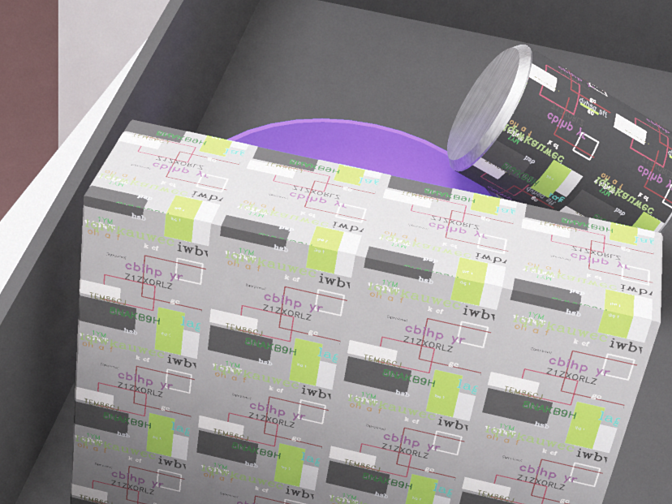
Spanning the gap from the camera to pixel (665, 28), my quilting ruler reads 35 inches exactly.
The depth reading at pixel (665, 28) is 35 inches.
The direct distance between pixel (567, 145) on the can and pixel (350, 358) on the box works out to 8 inches.
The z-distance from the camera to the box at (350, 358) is 21 inches.
